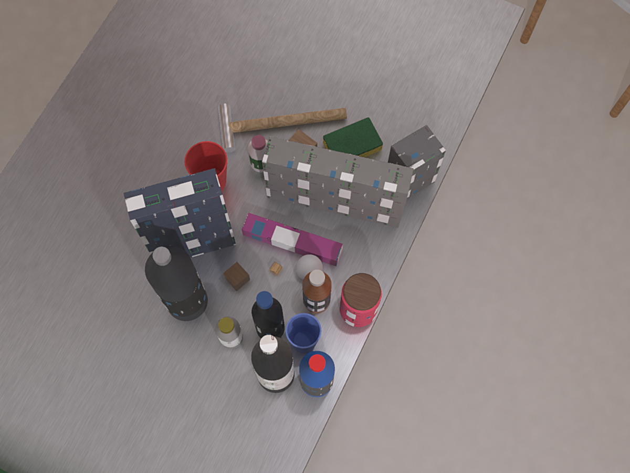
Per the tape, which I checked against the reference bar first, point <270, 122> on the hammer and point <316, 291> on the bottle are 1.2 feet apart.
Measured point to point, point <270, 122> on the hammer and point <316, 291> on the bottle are 1.2 feet apart.
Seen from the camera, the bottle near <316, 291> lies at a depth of 4.2 feet.
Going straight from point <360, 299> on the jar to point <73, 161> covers 2 feet.
